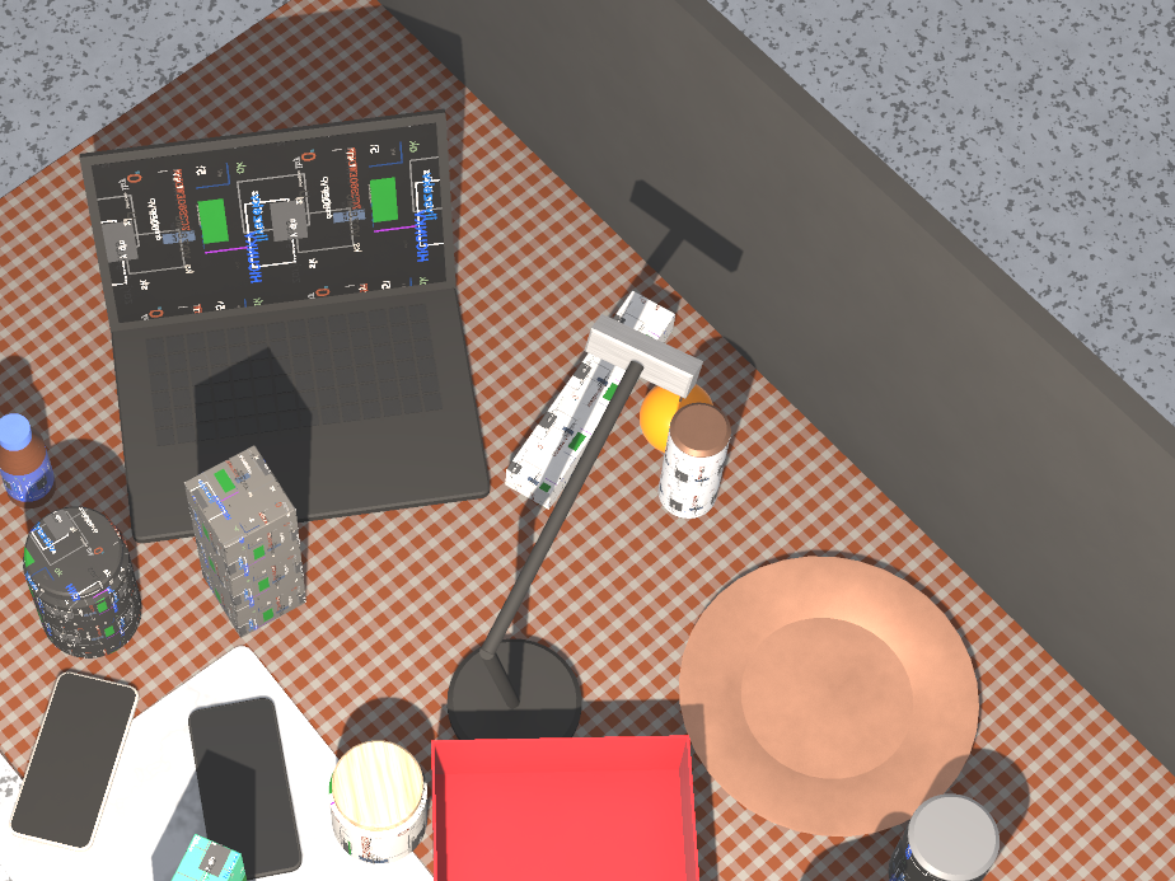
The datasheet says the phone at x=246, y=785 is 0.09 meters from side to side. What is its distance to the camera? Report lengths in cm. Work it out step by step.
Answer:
Actual span ≈ 9.0 cm (as stated)
Edges: (201, 798), (287, 783)
Apparent span = √((287 − 201)² + (798 − 783)²) = 87 px
Focal length ≈ 2590 px
Distance = focal length × actual span / apparent span = 2590 × 9.0 / 87 = 267.9 cm
